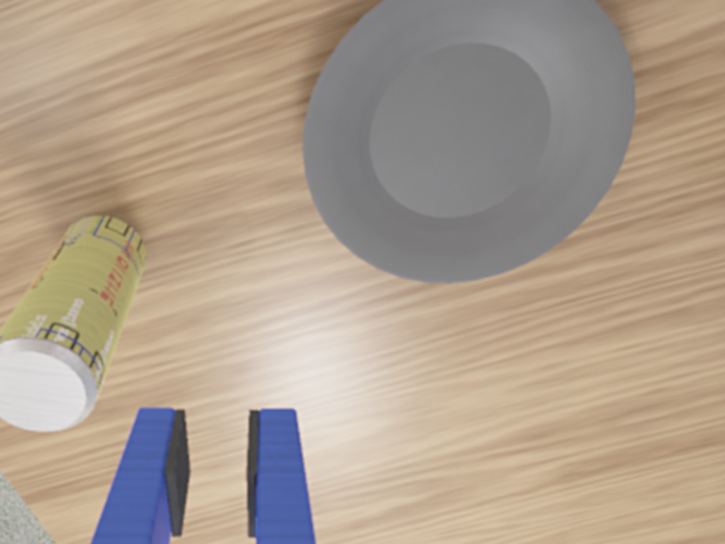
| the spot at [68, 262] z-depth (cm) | 29.3 |
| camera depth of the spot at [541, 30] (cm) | 32.6 |
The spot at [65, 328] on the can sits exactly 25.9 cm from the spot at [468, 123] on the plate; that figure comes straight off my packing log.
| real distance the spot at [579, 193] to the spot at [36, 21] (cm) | 34.2 |
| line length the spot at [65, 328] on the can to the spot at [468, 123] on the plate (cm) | 25.9 |
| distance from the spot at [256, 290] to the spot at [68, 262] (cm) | 13.8 |
